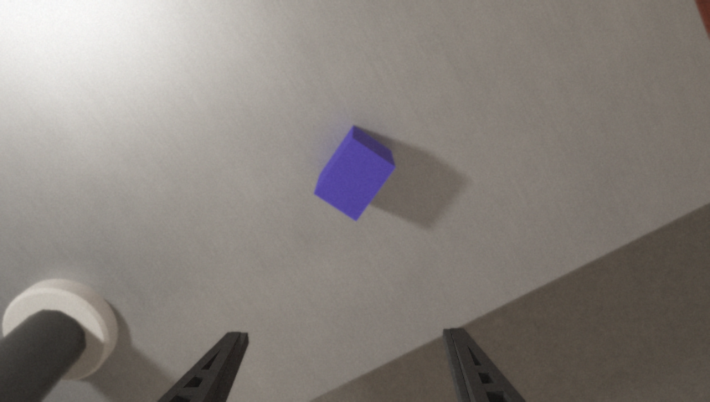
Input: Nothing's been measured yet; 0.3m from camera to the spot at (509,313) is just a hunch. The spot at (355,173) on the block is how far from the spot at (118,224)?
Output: 0.212m.
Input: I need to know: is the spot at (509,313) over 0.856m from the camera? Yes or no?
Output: Yes.
